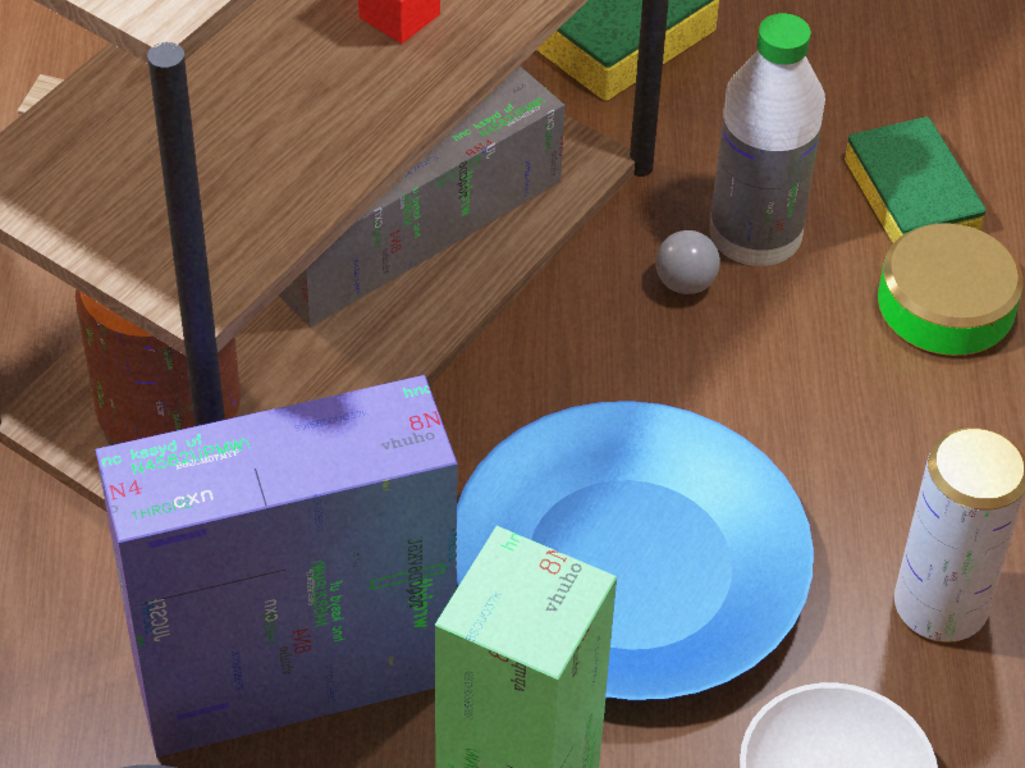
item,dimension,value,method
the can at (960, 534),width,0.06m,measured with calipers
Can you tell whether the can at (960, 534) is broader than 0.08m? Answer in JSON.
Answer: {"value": false}
